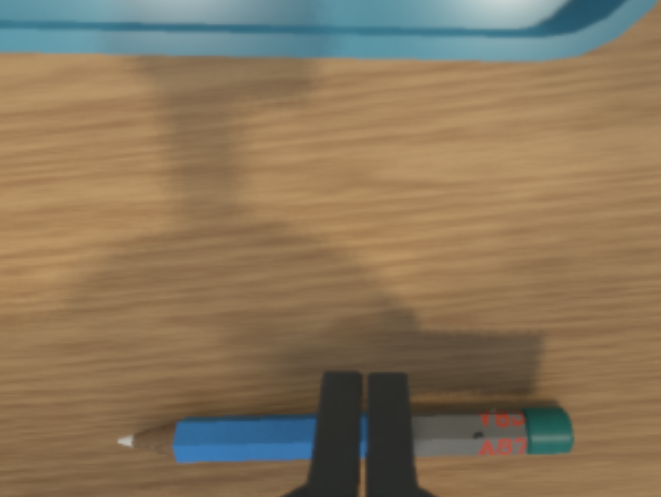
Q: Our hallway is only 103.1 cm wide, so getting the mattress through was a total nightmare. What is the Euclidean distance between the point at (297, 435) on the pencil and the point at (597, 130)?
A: Around 9.8 cm.
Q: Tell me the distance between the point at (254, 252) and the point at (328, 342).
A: Around 2.9 cm.
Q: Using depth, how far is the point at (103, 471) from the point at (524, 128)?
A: Around 14.3 cm.
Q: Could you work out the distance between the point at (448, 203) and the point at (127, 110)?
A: Around 7 cm.
